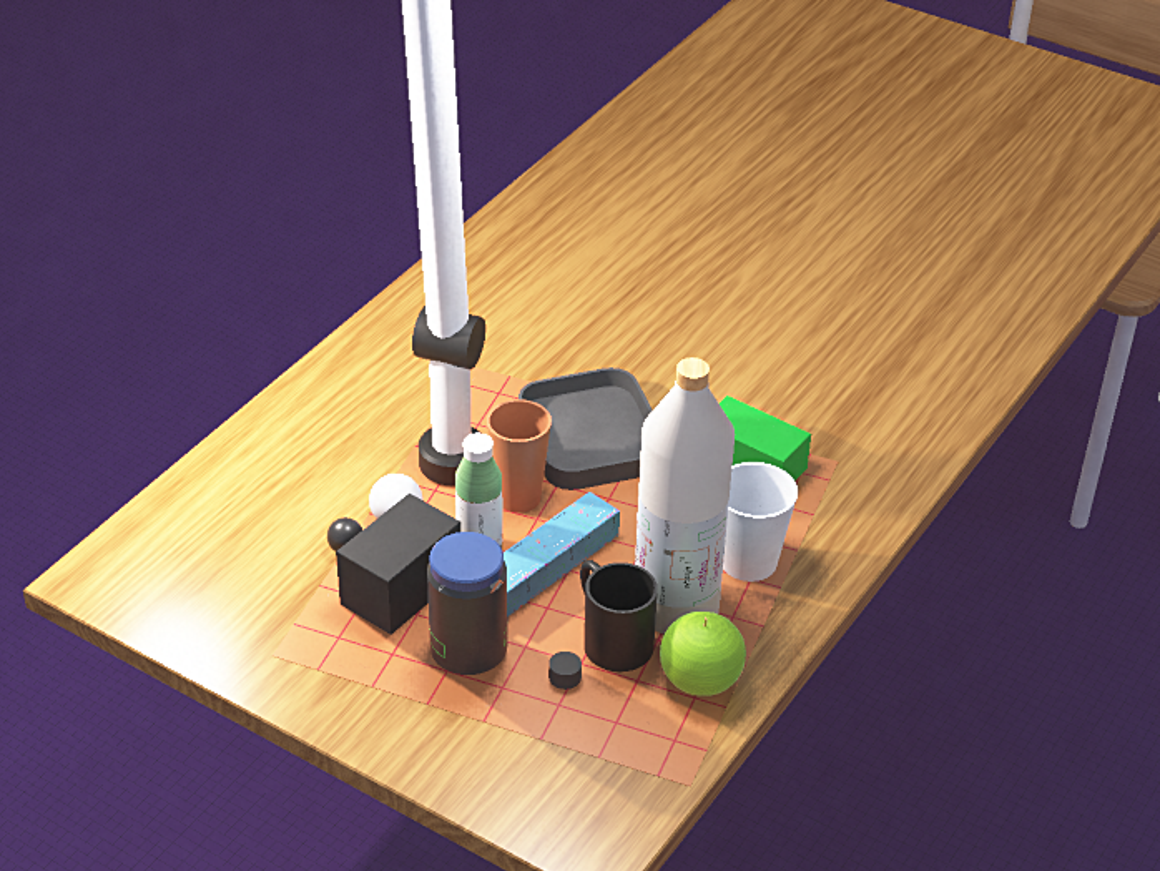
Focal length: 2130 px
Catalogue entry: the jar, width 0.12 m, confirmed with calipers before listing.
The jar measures 0.12 m across.
